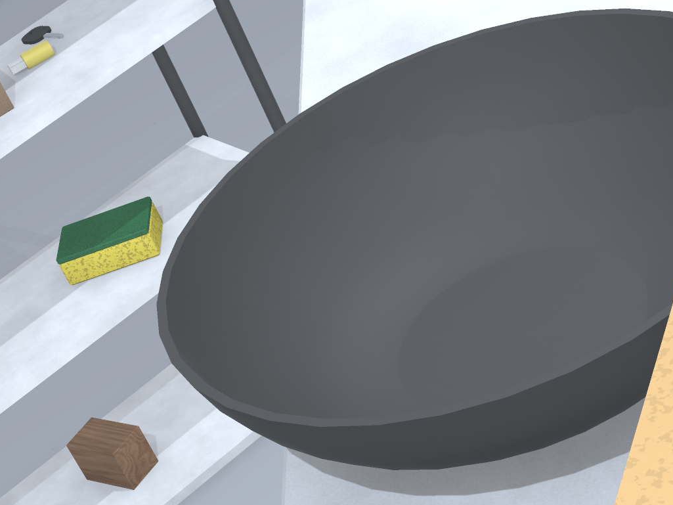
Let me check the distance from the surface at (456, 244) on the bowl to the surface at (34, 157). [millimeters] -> 2062 mm
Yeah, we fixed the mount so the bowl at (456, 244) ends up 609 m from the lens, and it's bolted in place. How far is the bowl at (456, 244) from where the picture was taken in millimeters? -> That 609 m doesn't fit this picture. I'd estimate 609 mm.
